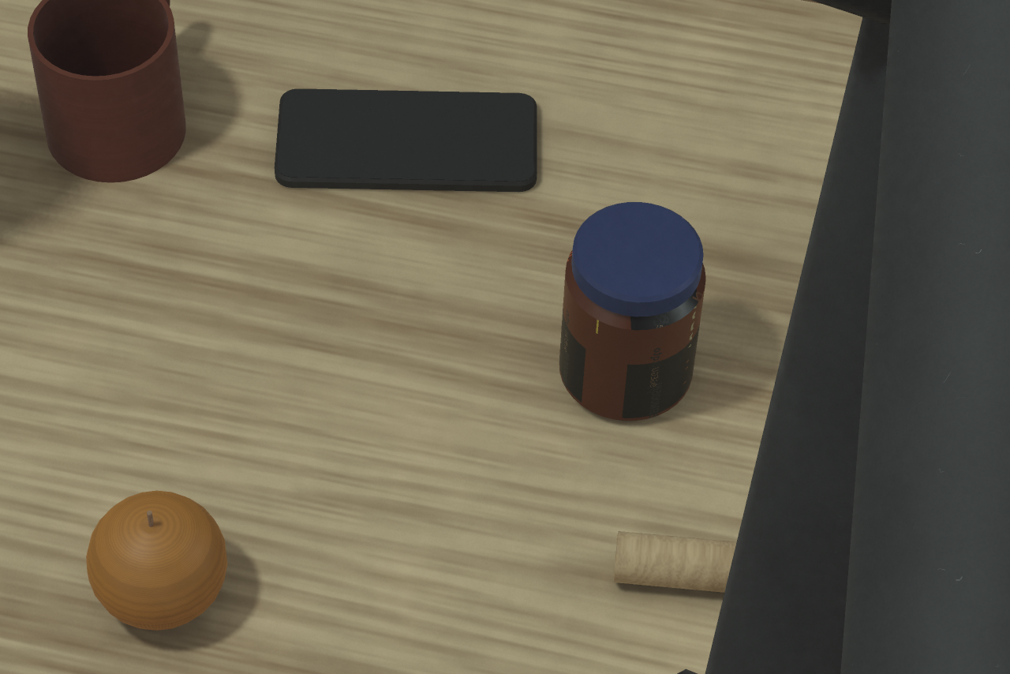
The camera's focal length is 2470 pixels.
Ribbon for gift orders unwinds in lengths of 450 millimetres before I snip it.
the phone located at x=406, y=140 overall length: 144 millimetres
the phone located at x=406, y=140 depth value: 1364 millimetres
